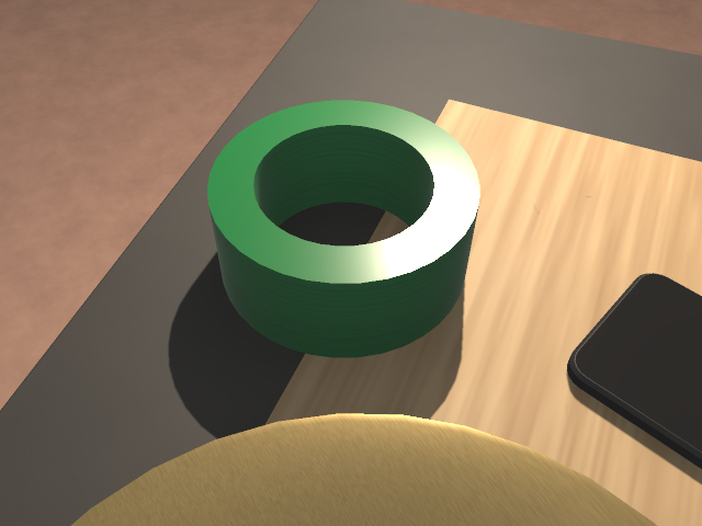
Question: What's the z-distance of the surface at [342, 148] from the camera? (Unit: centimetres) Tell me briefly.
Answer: Depth: 34.3 cm.

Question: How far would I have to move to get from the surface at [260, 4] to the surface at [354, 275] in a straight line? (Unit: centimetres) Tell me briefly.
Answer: The distance is about 173.6 cm.

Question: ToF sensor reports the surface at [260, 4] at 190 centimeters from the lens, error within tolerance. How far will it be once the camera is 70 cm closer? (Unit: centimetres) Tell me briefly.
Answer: That would be 120 cm.

